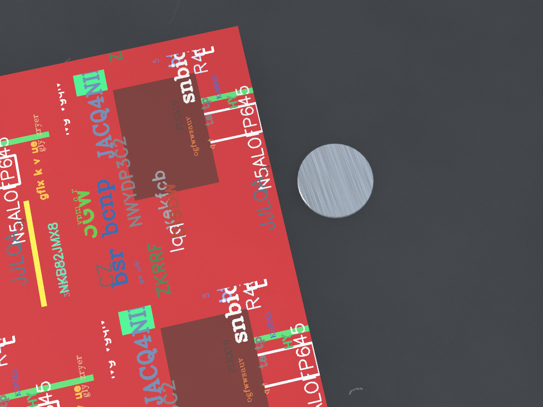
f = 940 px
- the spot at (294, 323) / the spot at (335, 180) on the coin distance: 0.05 m
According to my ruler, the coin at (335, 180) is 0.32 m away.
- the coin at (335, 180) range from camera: 0.32 m
